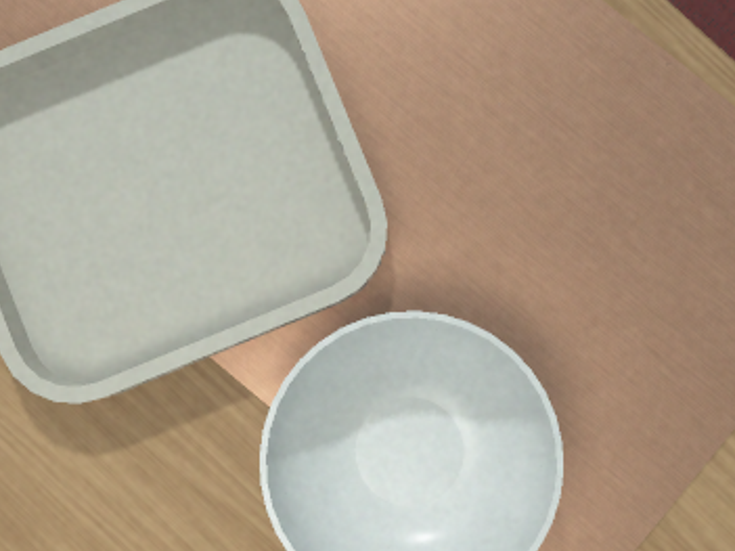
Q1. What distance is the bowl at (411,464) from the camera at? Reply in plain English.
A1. The bowl at (411,464) sits about 455 mm away.

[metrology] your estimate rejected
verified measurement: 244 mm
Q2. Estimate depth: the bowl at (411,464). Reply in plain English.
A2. It's 244 mm, as stated.

